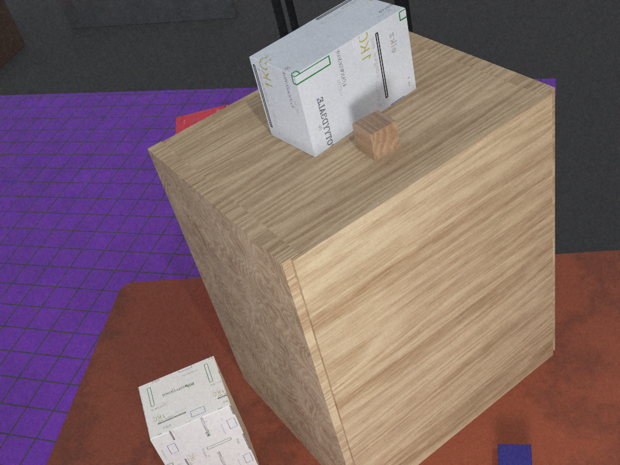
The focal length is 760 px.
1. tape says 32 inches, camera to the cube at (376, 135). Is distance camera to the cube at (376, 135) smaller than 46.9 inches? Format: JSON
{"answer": true}
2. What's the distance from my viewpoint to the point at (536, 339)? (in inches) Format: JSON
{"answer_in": 43.3}
